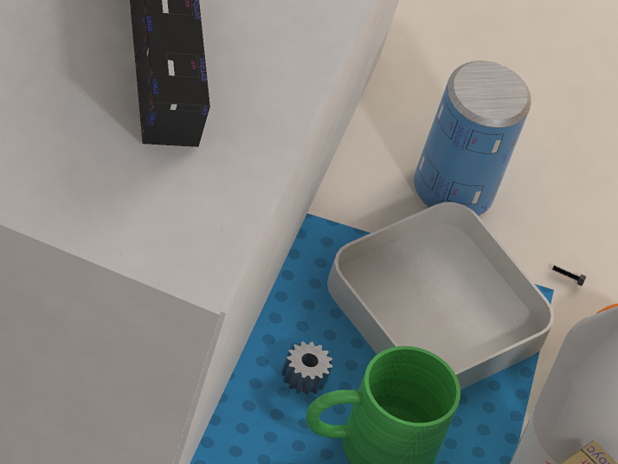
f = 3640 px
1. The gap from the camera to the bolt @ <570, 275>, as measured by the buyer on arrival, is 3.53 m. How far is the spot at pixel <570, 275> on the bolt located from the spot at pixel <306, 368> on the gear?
~0.31 m
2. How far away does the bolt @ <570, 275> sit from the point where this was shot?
3.53 m
